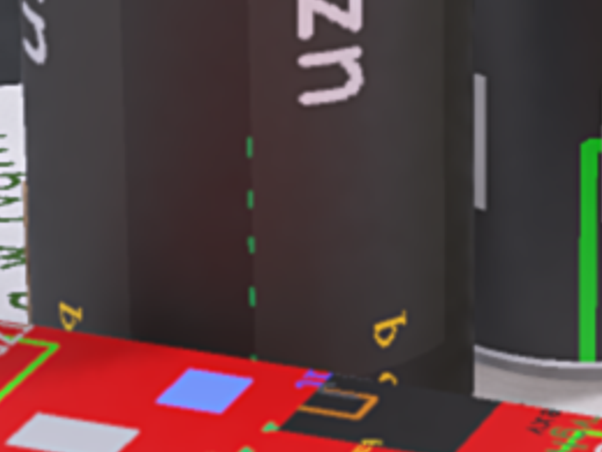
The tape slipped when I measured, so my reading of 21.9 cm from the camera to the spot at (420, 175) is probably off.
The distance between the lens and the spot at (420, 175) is 67 cm.
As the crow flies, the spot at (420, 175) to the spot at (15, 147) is 23.3 cm.
